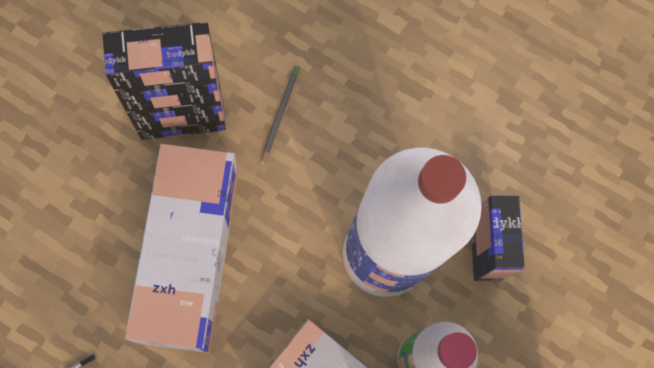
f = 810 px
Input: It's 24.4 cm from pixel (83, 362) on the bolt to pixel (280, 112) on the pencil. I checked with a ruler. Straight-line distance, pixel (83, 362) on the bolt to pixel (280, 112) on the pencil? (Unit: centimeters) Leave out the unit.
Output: 24.4
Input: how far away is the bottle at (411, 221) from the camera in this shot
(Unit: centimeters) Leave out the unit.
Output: 43.8
